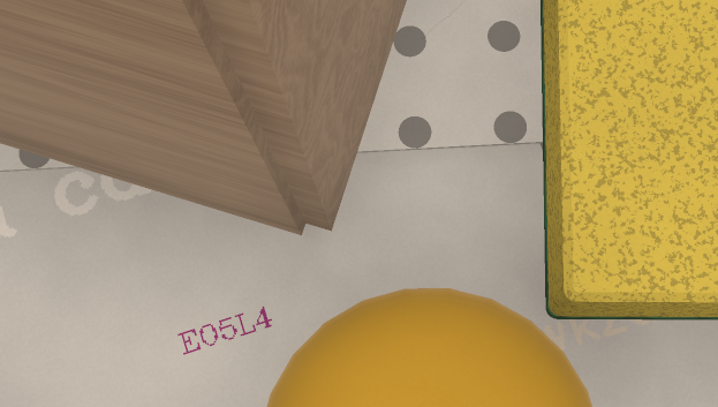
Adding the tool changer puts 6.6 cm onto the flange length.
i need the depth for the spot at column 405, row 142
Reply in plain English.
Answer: Maybe 31.7 cm.
